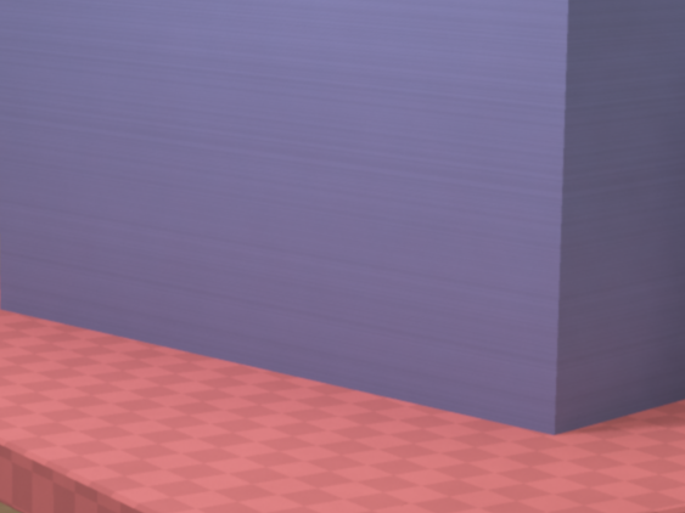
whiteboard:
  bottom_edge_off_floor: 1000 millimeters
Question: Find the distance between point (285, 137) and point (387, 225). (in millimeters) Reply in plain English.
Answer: 78 millimeters or so.

